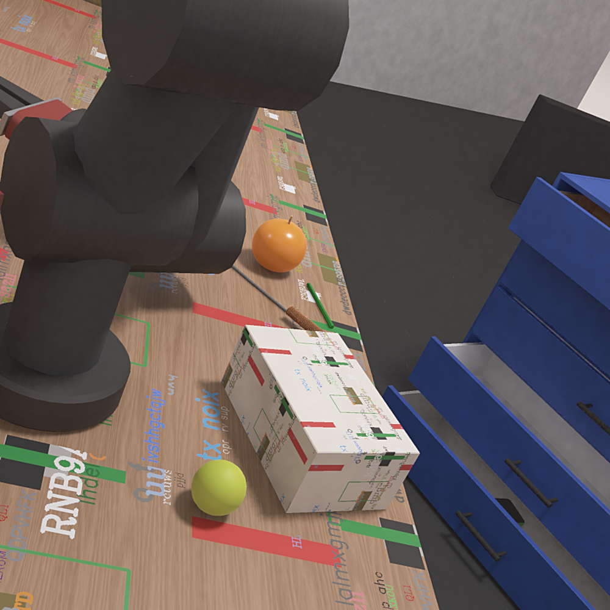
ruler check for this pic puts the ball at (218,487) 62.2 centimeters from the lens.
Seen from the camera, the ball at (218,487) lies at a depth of 62.2 centimeters.
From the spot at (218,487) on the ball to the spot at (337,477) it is 10 centimeters.
